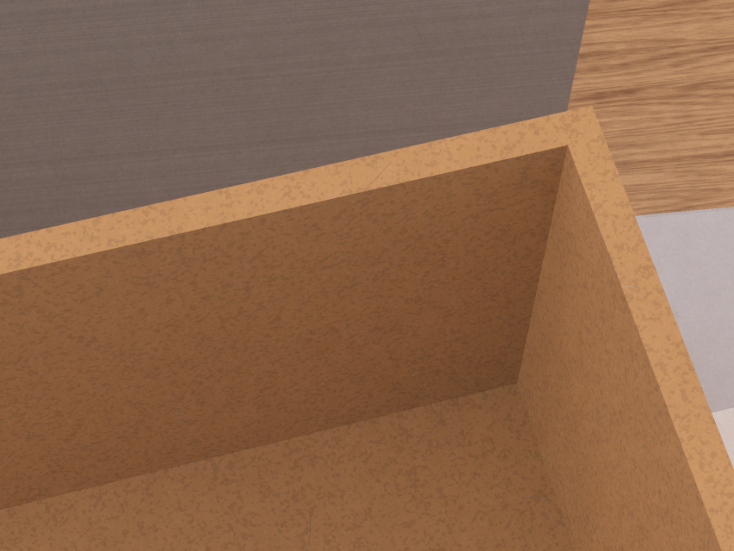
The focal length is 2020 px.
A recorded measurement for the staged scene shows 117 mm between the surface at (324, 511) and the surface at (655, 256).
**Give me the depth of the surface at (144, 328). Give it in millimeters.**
Depth: 442 mm.

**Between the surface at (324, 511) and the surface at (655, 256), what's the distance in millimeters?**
117 mm, going by the figure you gave.

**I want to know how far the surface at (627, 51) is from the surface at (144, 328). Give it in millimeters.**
I get 1329 mm.

